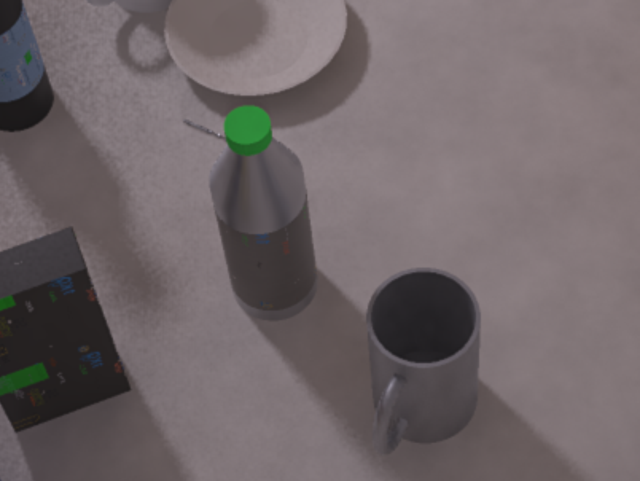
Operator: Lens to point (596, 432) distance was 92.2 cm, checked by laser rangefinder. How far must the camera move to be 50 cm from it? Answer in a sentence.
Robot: That comes to 42.2 cm.
